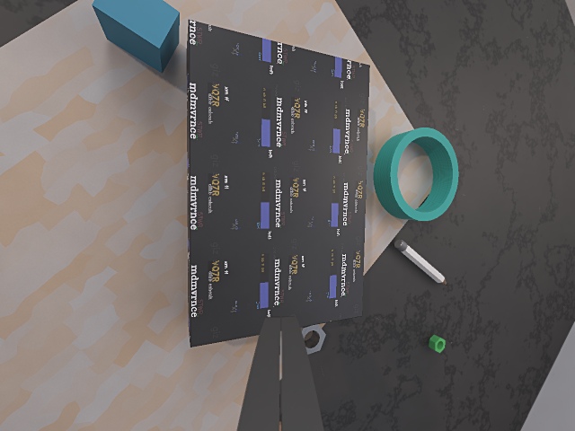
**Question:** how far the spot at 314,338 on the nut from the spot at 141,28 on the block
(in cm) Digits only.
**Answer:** 26.9

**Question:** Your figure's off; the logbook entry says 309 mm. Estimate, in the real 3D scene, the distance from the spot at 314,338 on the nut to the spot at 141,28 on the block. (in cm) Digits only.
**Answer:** 30.9

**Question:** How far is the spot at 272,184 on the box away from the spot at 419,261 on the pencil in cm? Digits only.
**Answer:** 22.7

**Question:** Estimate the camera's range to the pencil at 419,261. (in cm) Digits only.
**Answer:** 33.6

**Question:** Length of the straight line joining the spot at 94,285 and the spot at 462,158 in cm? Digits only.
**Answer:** 44.8

